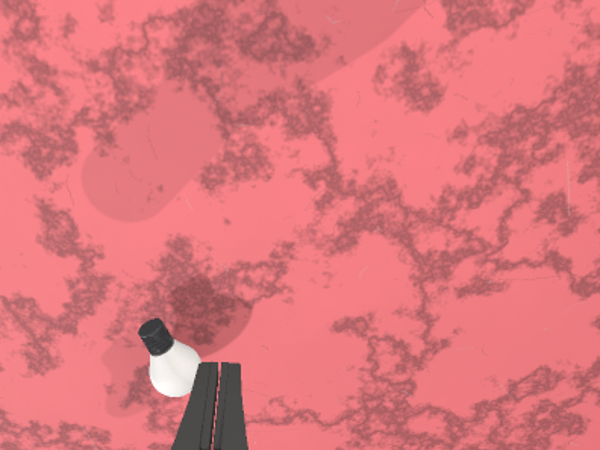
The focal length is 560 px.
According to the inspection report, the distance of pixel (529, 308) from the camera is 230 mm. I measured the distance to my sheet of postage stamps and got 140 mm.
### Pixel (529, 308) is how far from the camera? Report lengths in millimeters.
230 mm

